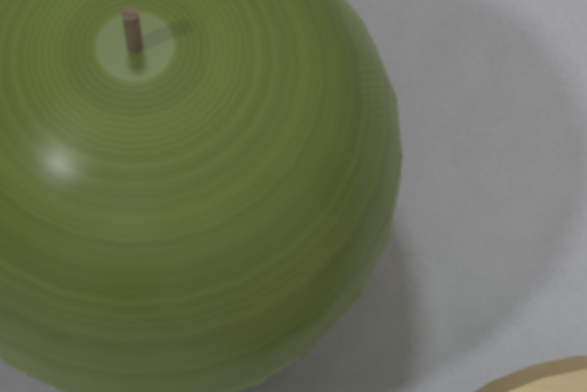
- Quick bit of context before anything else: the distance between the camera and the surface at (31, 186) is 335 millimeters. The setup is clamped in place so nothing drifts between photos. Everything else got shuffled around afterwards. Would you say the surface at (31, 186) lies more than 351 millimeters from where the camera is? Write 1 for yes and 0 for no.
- 0
